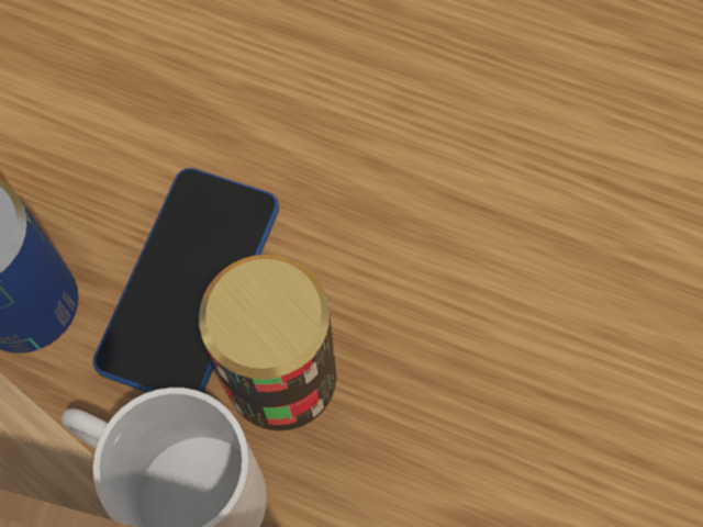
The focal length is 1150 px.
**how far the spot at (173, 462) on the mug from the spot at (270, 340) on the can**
About 138 millimeters.

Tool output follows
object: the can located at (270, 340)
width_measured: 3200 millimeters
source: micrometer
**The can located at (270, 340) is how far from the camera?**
About 569 millimeters.

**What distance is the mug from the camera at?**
About 665 millimeters.

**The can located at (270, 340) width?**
Roughly 62 millimeters. The 3200 millimeters figure must have the wrong number or unit.

